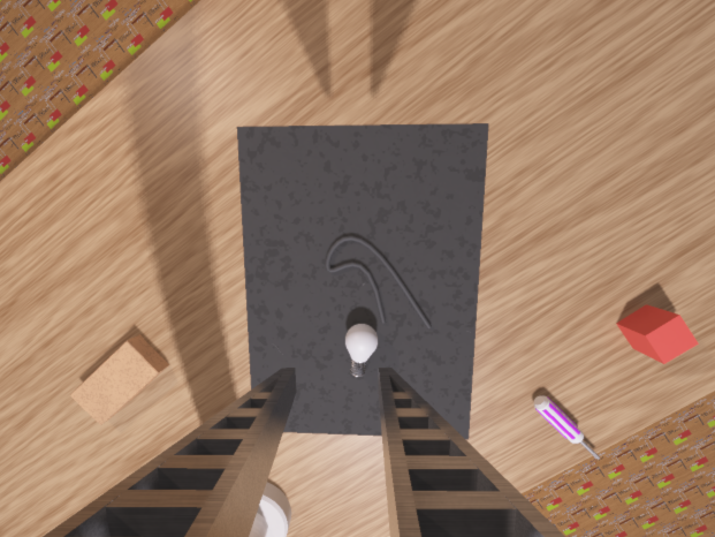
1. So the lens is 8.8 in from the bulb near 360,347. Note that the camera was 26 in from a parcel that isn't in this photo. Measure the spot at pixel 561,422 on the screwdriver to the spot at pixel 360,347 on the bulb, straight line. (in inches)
Roughly 6.7 in.
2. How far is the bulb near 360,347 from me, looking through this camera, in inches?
8.8 in.
